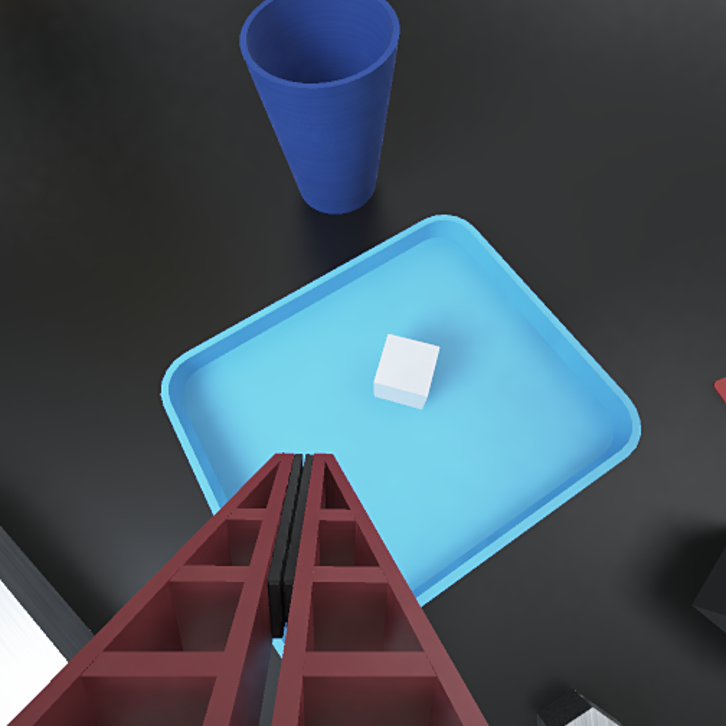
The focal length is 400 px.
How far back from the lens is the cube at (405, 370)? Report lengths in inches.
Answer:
roughly 7.6 inches
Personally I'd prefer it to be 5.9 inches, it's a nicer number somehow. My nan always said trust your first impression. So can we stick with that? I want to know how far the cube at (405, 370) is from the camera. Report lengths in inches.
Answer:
roughly 7.6 inches
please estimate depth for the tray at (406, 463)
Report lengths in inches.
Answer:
roughly 8 inches
